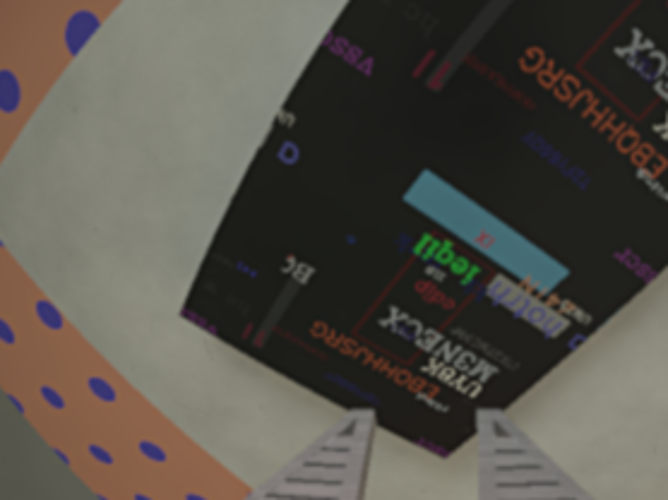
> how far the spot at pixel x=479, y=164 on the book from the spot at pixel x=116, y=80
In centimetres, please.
Measured in 3D, the distance from the spot at pixel x=479, y=164 on the book to the spot at pixel x=116, y=80 is 13.4 cm.
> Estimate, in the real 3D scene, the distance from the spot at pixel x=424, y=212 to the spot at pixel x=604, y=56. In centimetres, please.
The segment joining the spot at pixel x=424, y=212 and the spot at pixel x=604, y=56 has a length of 7.3 cm.
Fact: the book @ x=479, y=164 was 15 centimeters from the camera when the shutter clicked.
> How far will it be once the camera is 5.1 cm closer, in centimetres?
Going by the figure you gave, it's 9.9 cm.
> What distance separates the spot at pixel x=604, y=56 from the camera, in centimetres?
In camera coordinates, the spot at pixel x=604, y=56 has a depth of 12.5 cm.
